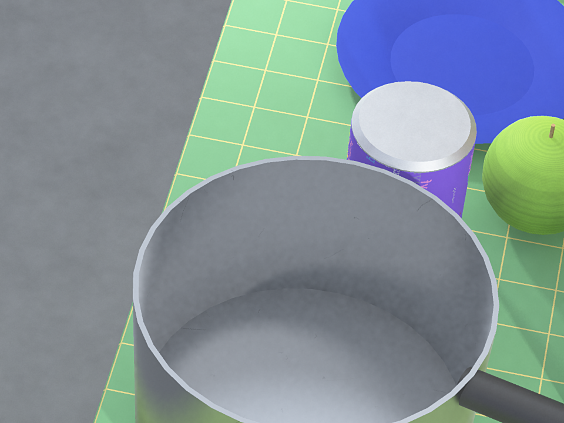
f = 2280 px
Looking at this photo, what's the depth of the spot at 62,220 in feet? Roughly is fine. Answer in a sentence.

It's roughly 9 ft from the lens.

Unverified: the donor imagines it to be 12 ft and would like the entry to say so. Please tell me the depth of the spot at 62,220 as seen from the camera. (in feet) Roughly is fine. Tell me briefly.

Looks like 9 ft.

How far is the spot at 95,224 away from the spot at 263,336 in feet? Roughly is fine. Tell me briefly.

Estimated: 4 ft.

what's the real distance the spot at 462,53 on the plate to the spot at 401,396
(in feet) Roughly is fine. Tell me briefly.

Roughly 1 ft in a straight line.

